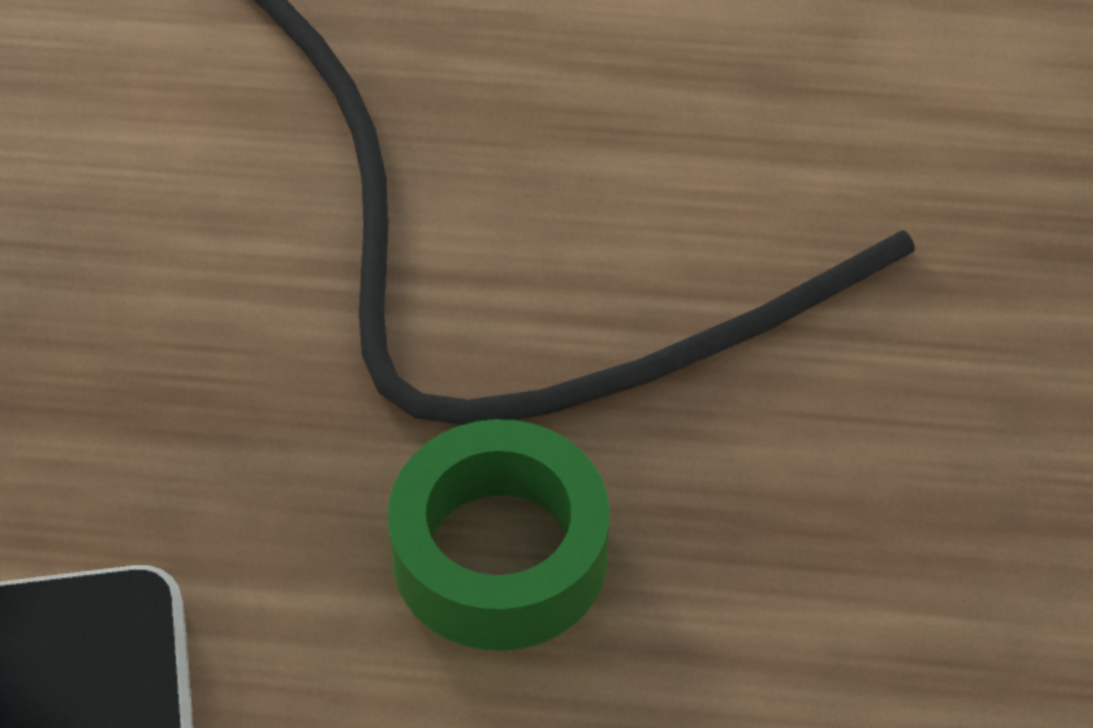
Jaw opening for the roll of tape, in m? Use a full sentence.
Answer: Measured across, the roll of tape comes to 0.047 metres.
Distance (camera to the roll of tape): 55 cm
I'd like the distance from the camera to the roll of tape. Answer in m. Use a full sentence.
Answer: The roll of tape has a depth from the camera of 0.55 metres.
